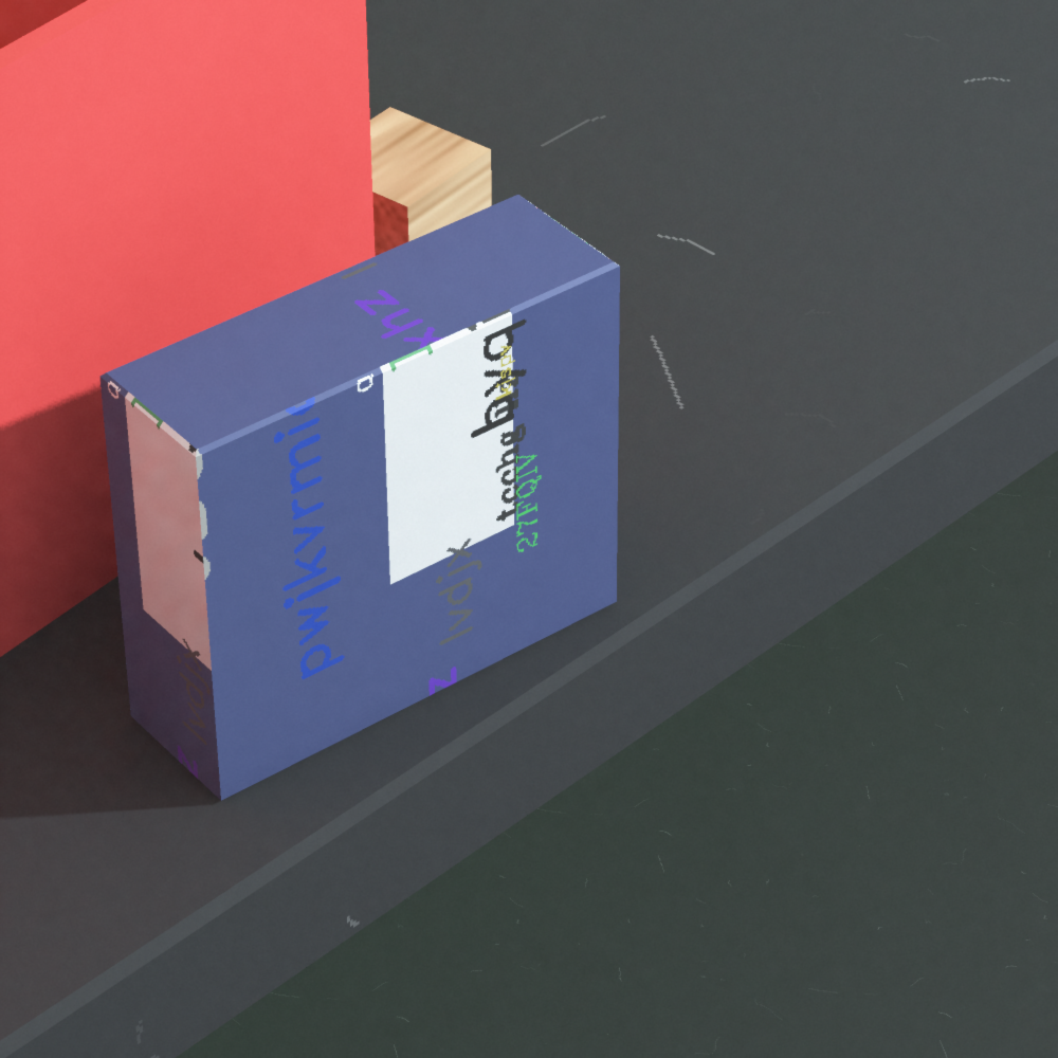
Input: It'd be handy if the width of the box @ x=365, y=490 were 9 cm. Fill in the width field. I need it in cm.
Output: Edge to edge, the box @ x=365, y=490 spans 9.7 cm.
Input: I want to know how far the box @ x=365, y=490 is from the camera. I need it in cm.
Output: The box @ x=365, y=490 sits 67.2 cm from the camera.
